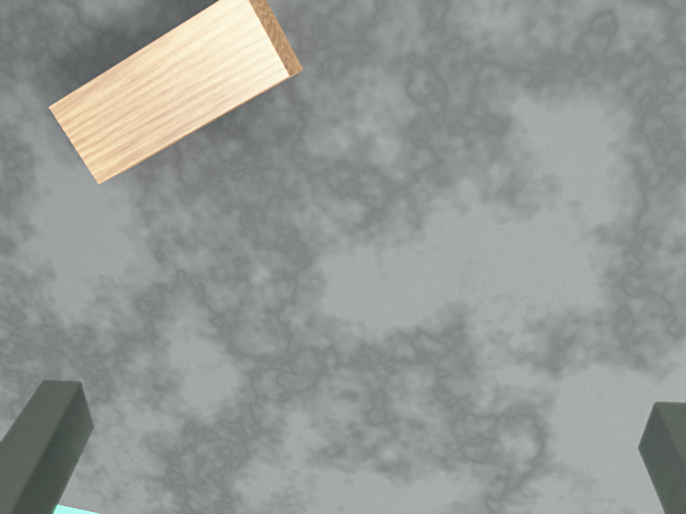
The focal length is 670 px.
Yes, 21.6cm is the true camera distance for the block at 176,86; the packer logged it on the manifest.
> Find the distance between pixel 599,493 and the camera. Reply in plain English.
27.8cm.
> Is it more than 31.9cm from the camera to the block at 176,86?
no
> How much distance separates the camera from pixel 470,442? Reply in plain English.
It's 27.7cm away.
